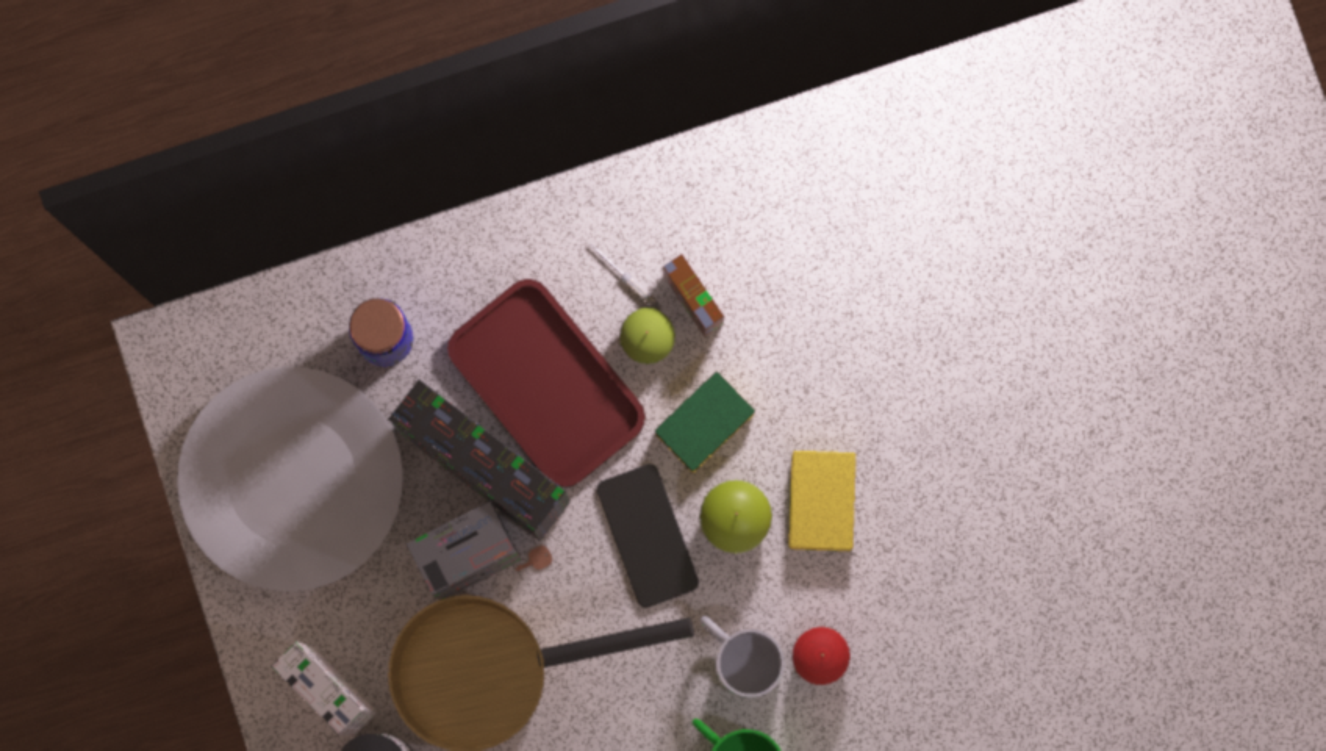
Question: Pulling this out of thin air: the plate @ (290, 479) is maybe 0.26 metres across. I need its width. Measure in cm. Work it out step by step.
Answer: Distance ≈ 385.1 cm
Edges: (179, 478), (401, 478)
Size in pixels = 401 - 179 = 222 px
Focal length ≈ 3450 px
True size = distance · size in pixels / focal length = 385.1 · 222 / 3450 = 24.8 cm
